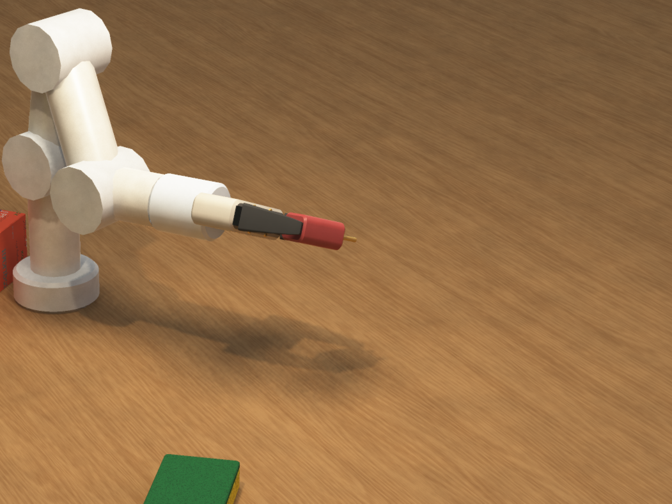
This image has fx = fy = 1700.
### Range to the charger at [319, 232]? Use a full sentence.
The distance between the lens and the charger at [319, 232] is 155 cm.

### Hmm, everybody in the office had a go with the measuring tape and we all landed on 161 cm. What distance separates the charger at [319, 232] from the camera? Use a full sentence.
The charger at [319, 232] has a depth from the camera of 161 cm.

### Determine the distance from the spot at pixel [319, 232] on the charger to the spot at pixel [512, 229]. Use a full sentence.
The spot at pixel [319, 232] on the charger and the spot at pixel [512, 229] are 54 cm apart.

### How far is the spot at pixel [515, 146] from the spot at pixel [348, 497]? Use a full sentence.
The Euclidean distance from the spot at pixel [515, 146] to the spot at pixel [348, 497] measures 96 cm.

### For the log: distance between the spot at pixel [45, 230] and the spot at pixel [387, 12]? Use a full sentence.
Measured in 3D, the distance from the spot at pixel [45, 230] to the spot at pixel [387, 12] is 130 cm.

